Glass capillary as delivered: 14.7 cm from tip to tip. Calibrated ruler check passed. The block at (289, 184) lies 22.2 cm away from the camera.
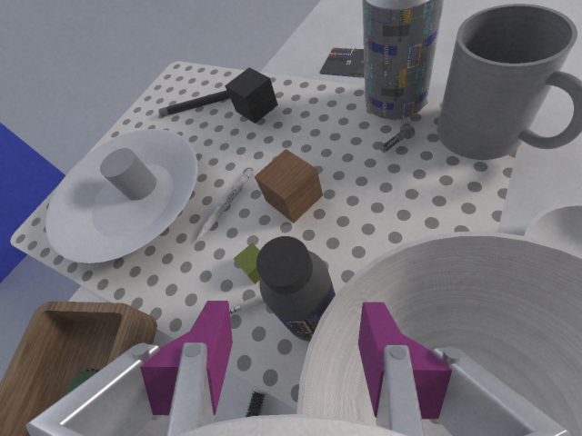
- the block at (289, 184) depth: 22.2 cm.
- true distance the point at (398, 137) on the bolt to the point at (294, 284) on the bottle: 16.7 cm.
